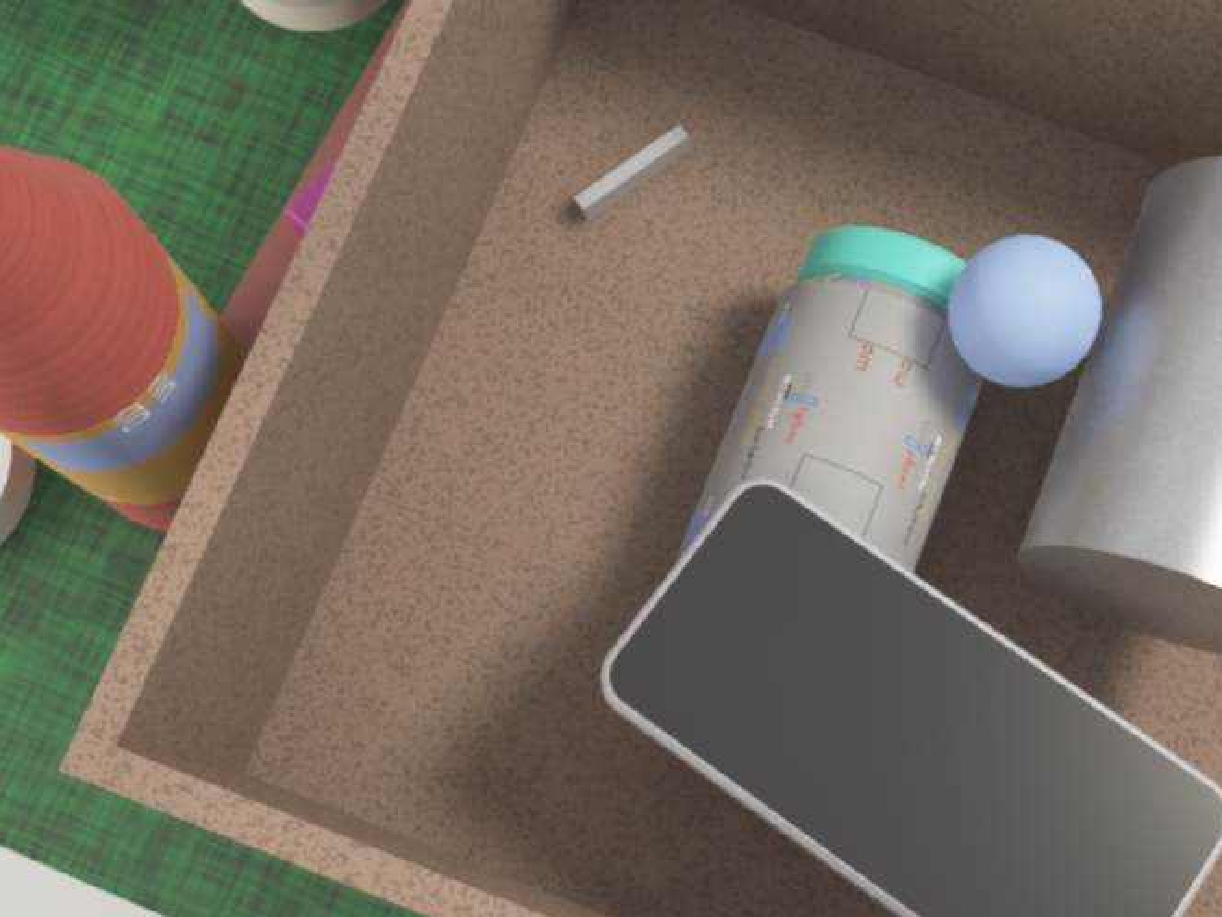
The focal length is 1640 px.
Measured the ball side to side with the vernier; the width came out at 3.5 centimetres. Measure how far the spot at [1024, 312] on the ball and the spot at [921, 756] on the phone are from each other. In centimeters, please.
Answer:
Approx. 10.6 cm
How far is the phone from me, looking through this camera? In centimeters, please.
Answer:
Approx. 37.3 cm
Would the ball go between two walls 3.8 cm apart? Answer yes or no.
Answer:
Yes
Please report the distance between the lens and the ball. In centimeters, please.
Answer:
Approx. 38.2 cm
